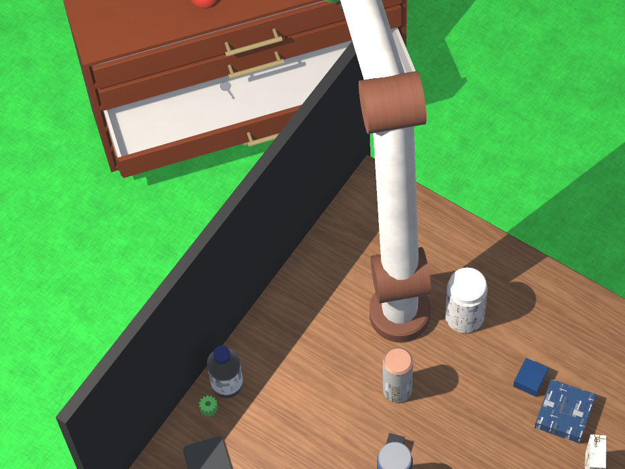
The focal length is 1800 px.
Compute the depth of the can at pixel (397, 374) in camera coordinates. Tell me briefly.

It's about 316 cm away.

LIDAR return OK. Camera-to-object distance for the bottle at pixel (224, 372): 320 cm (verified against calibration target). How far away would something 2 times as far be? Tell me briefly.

That comes to 640 cm.

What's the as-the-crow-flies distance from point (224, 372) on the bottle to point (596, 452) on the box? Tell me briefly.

I get 67 cm.

